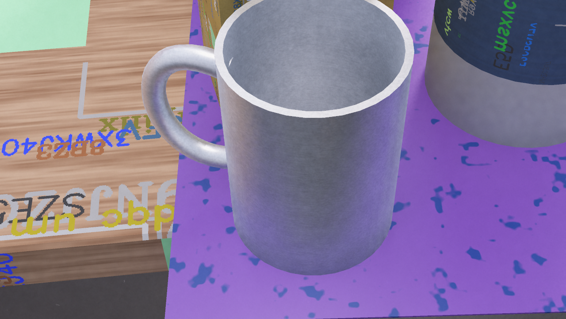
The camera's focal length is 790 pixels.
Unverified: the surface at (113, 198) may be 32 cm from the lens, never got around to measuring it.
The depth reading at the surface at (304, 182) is 28 cm.
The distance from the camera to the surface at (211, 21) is 34 cm.
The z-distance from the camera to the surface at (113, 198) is 35 cm.
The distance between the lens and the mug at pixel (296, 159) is 27 cm.
